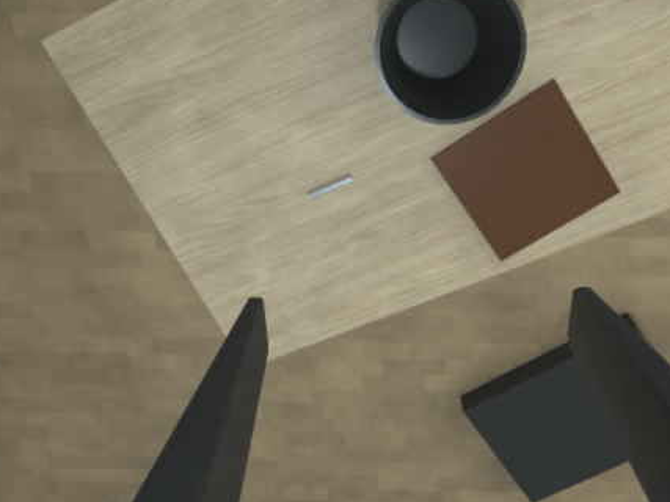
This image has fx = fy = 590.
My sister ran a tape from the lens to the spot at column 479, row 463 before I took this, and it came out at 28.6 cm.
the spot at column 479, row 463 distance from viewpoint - 28.6 cm
